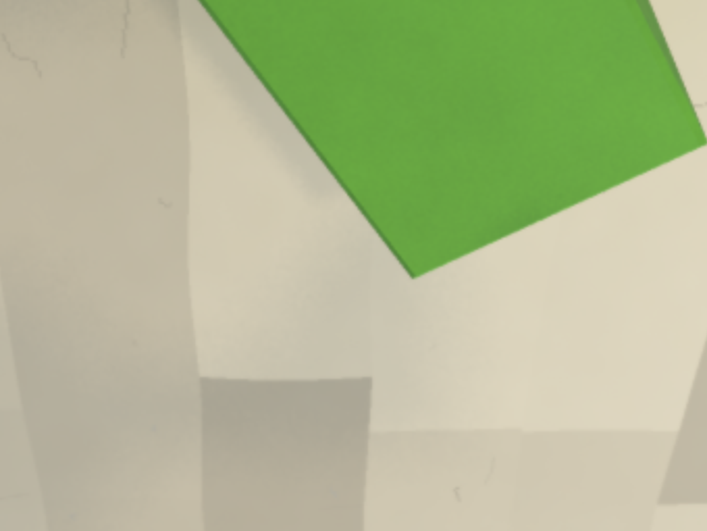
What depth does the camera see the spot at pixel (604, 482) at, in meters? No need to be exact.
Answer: The camera is separated from the spot at pixel (604, 482) by 0.33m.
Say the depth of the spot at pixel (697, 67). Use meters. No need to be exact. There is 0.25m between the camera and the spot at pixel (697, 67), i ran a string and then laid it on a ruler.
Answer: Measured from the camera, the spot at pixel (697, 67) is 0.25m away.
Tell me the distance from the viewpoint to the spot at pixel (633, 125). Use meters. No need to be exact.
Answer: In camera coordinates, the spot at pixel (633, 125) has a depth of 0.18m.
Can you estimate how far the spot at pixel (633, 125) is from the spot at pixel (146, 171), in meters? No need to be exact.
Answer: From the spot at pixel (146, 171) to the spot at pixel (633, 125) it is 0.12m.
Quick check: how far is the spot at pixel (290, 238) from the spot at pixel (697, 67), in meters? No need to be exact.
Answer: A straight line from the spot at pixel (290, 238) to the spot at pixel (697, 67) would be 0.09m long.
